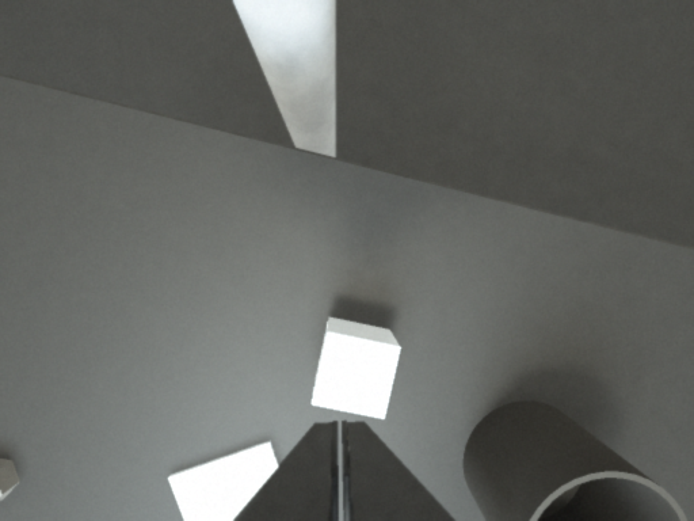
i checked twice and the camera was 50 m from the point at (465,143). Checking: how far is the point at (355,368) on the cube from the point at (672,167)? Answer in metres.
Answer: Roughly 1.329 m.
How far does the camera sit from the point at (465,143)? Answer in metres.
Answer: It looks closer to 1.073 m, so I'd double-check that 50 m.
